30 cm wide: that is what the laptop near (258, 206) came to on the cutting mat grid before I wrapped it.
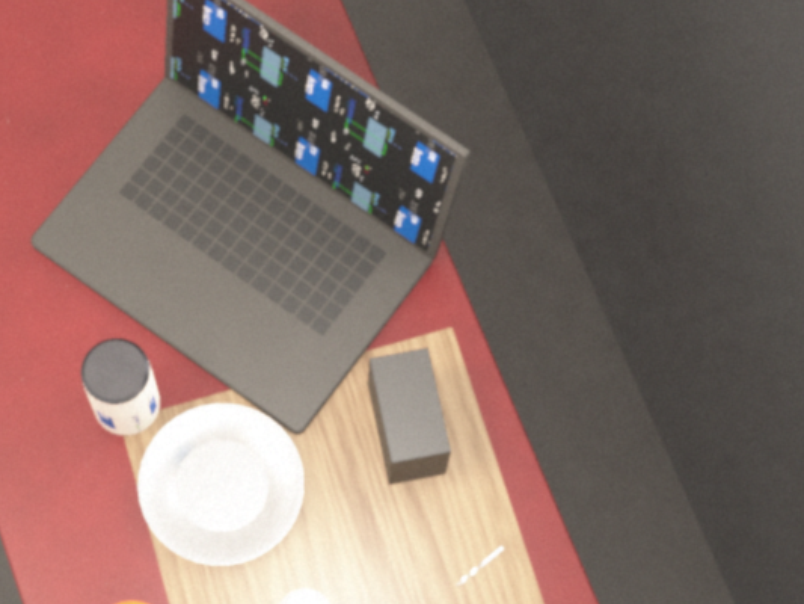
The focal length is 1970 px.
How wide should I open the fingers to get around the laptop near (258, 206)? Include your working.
Physical size ≈ 30.0 cm (your figure)
Answer: 30.0 cm
